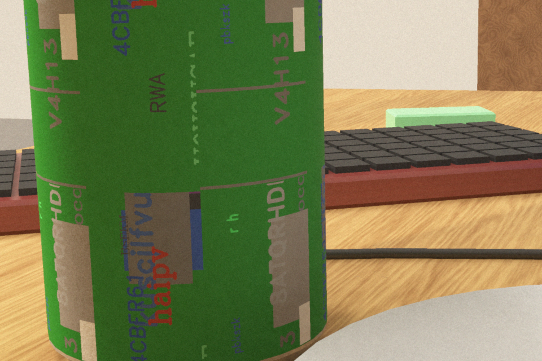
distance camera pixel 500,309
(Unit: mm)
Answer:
222 mm
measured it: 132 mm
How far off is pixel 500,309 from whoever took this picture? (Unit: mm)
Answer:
132 mm
